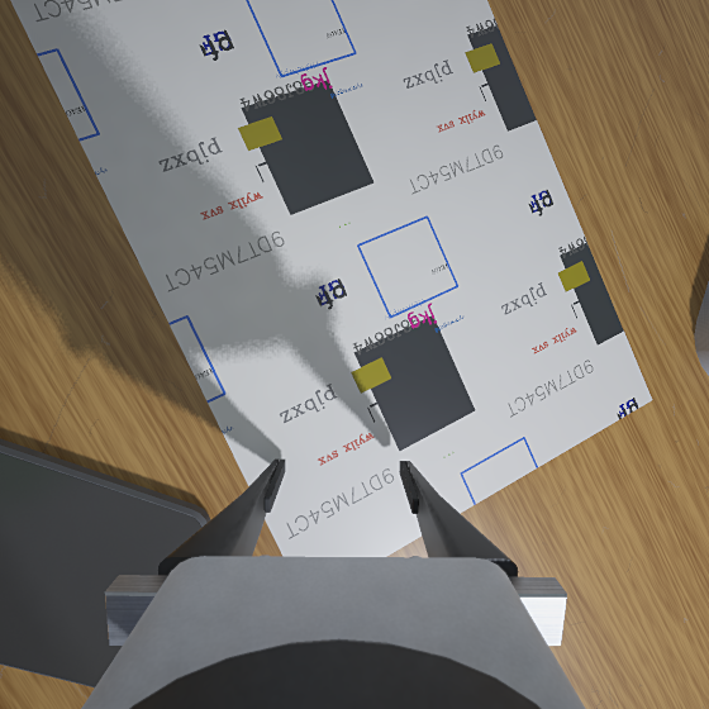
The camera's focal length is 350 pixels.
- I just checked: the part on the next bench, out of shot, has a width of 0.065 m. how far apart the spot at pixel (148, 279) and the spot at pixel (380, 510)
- Roughly 0.148 m in a straight line.
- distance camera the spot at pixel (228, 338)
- That's 0.157 m.
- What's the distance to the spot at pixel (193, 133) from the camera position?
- Roughly 0.156 m from the viewpoint.
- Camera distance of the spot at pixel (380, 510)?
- Approximately 0.167 m.
